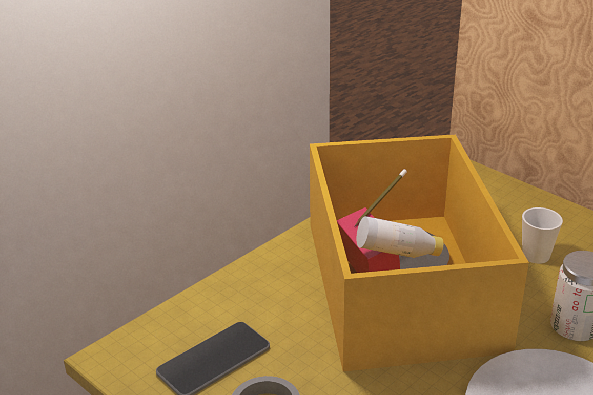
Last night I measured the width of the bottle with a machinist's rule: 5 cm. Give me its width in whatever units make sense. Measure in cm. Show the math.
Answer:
Actual size ~ 5.0 cm (your figure)
So the width is 5.0 cm.
